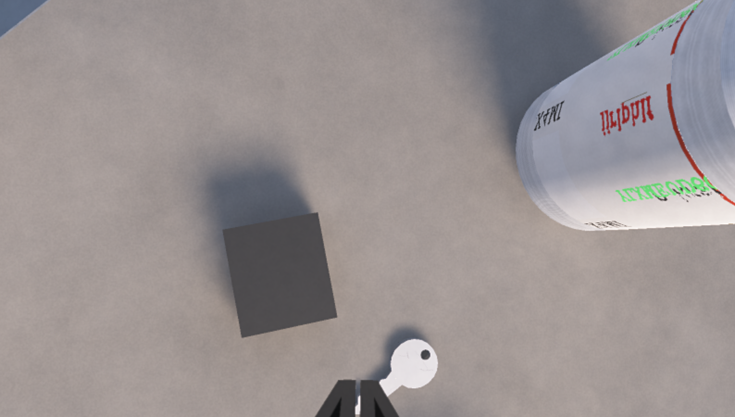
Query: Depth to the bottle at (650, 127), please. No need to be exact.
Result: 0.14 metres.
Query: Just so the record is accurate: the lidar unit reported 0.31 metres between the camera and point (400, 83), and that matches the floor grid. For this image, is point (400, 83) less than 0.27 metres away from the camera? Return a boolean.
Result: False
